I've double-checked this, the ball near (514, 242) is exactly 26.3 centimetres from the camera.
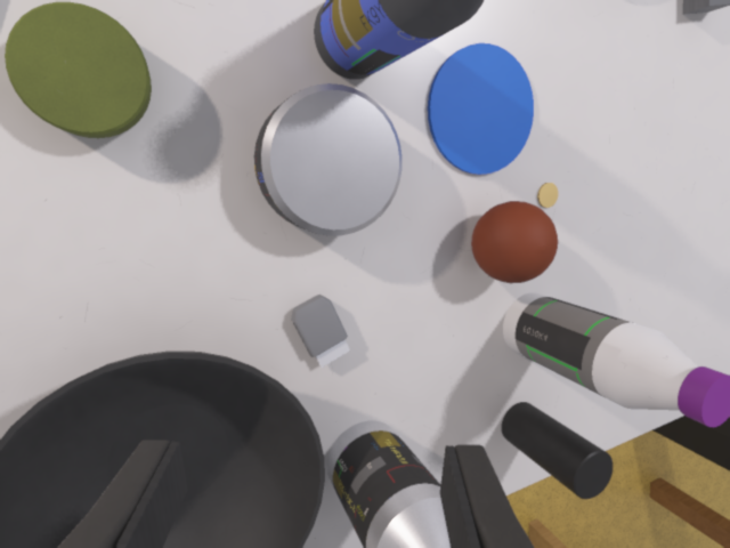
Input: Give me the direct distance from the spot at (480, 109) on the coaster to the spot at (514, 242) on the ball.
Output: I get 9.1 centimetres.
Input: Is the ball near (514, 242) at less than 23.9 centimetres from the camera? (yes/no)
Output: No
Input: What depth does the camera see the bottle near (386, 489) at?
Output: It's 24.1 centimetres away.
